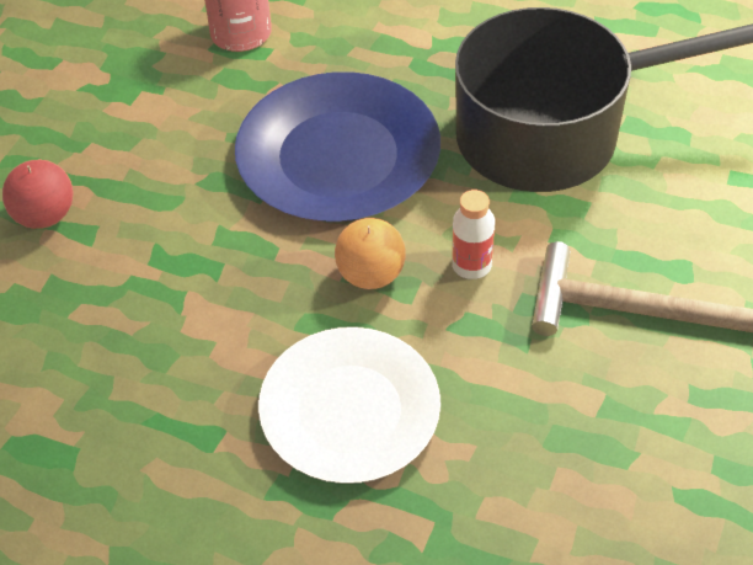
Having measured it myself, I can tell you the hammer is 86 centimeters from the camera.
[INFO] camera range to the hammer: 86 centimeters
